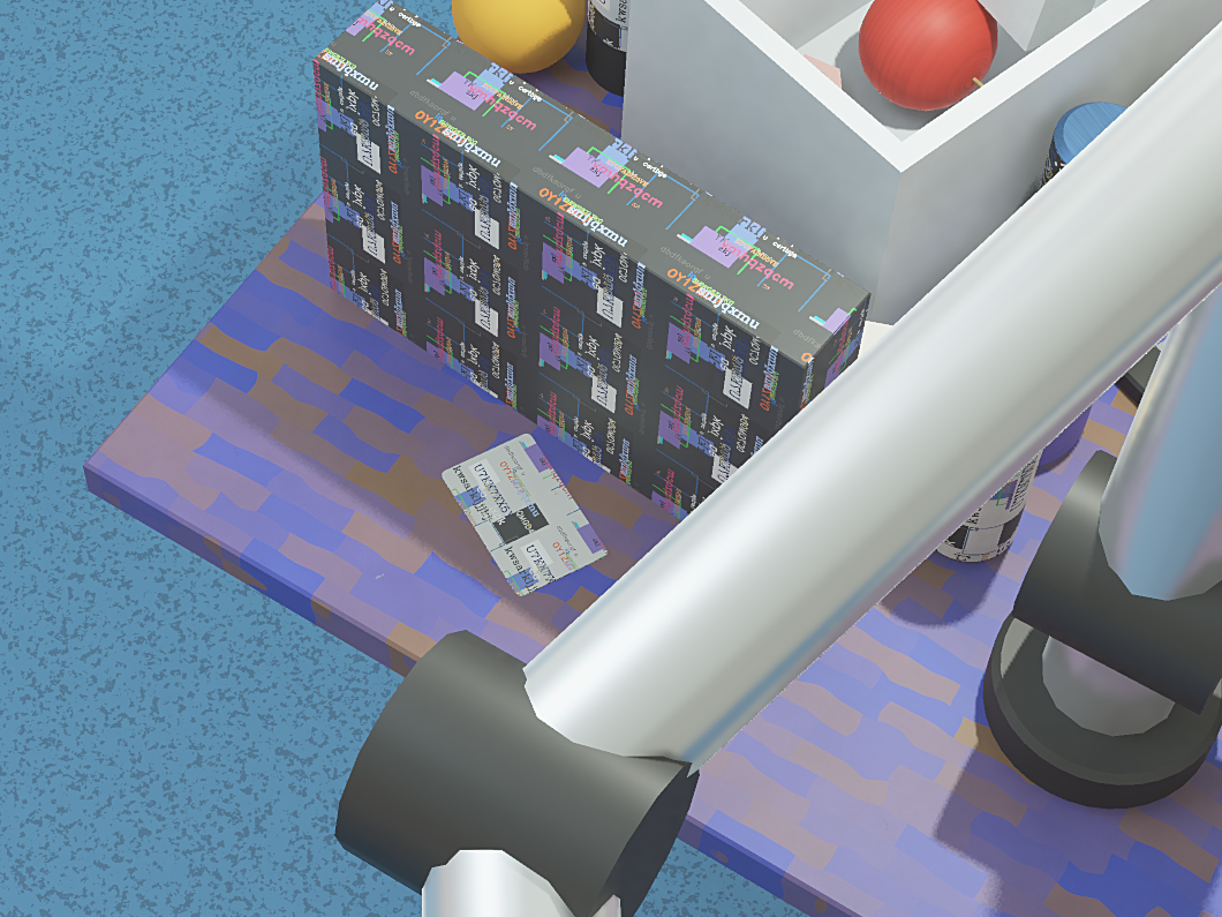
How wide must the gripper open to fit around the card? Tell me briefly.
About 5 cm across.
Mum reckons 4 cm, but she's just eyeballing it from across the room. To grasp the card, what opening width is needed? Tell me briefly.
I'd put it at 5 cm.
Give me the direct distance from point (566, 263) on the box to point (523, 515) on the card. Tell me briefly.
About 17 cm.
